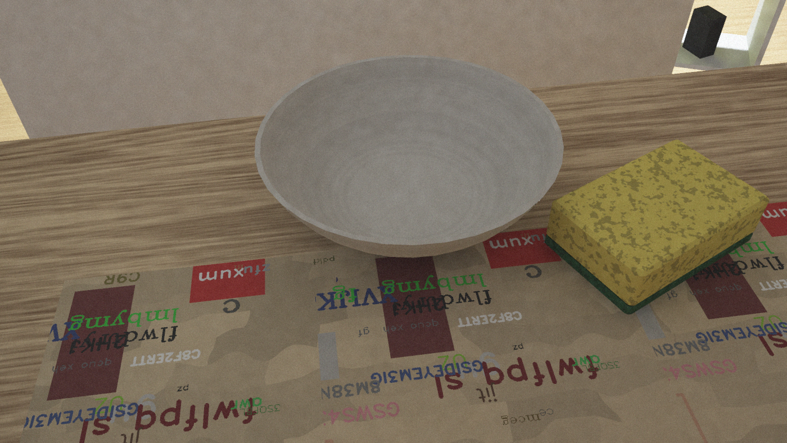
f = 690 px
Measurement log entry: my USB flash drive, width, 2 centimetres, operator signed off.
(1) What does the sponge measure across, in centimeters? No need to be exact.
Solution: 7 centimetres
